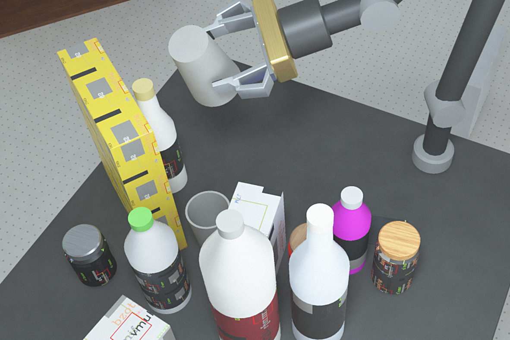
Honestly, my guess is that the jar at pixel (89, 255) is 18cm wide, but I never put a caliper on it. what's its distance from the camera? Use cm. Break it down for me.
Physical size ≈ 5.8 cm
Endpoints: (70, 264), (108, 245)
Size in pixels = √((108 - 70)² + (264 - 245)²) = 42 px
Focal length ≈ 670 px
Depth = focal length × physical size / size in pixels = 670 × 5.8 / 42 = 92.5 cm
